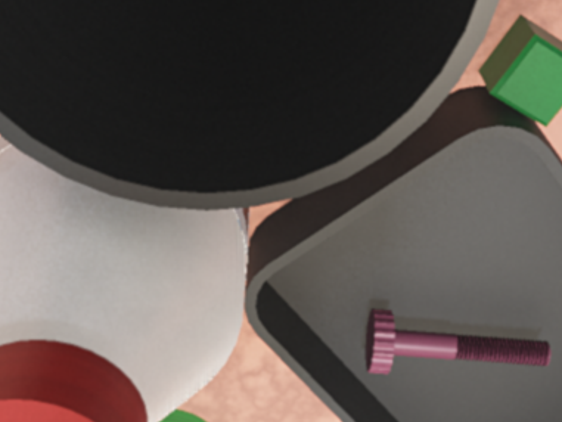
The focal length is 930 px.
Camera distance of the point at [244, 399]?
30.9 cm.
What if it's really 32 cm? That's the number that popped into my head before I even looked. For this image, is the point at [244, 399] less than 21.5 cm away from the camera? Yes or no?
No.
